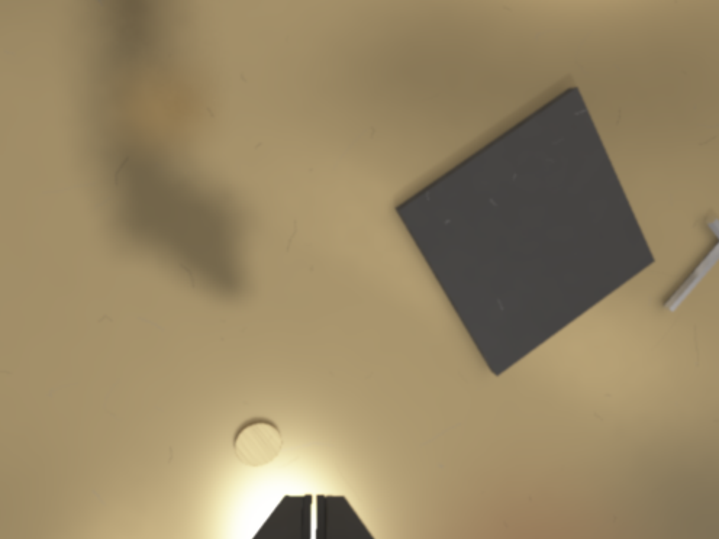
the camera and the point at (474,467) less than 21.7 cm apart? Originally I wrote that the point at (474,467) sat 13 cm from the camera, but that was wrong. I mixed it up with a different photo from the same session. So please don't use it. No
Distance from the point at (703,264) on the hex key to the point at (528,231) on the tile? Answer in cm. ~9.3 cm
